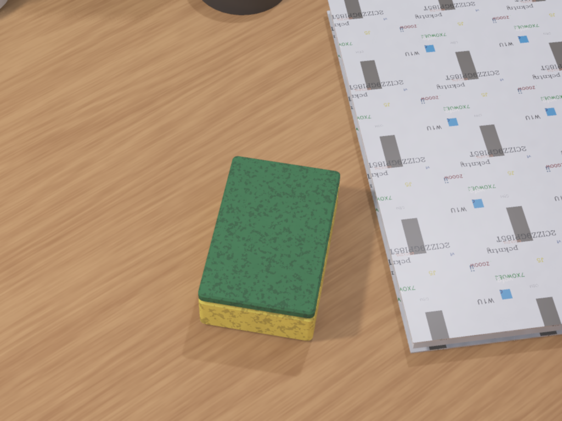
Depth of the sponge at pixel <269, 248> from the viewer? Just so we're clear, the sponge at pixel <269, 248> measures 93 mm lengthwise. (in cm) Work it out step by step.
Actual span ≈ 9.3 cm (from the question)
Endpoints: (252, 331), (283, 163)
Span in pixels = √((283 - 252)² + (331 - 163)²) = 171 px
Focal length ≈ 1150 px
Distance from the camera = focal length × actual span / span in pixels = 1150 × 9.3 / 171 = 62.5 cm
